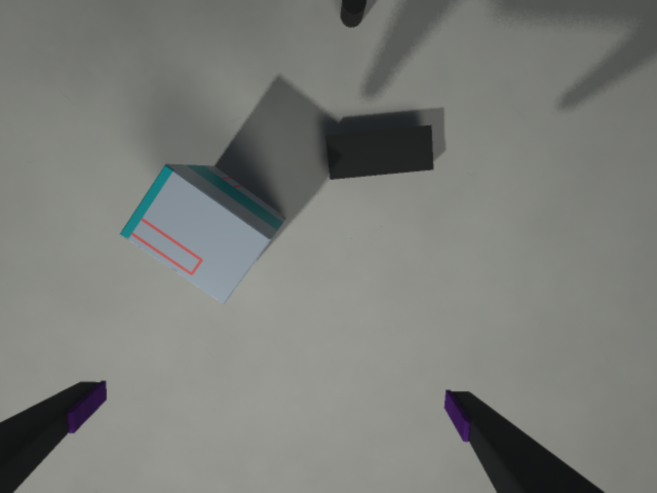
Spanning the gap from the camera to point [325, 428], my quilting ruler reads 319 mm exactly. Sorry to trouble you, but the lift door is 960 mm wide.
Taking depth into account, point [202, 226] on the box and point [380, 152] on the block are 123 mm apart.
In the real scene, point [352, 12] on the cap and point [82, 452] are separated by 370 mm, point to point.
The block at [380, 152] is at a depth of 260 mm.
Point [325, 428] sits 319 mm from the camera.
